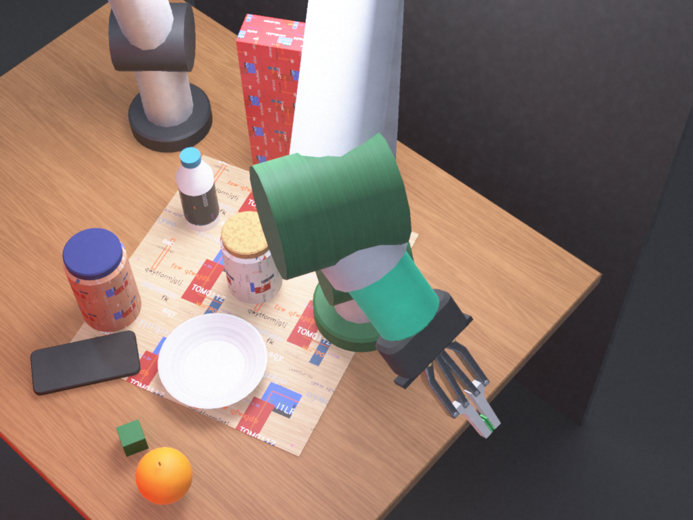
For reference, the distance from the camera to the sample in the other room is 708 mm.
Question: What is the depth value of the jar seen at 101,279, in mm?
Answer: 1514 mm

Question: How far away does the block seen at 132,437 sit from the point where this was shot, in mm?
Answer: 1493 mm

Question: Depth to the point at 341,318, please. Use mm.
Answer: 1587 mm

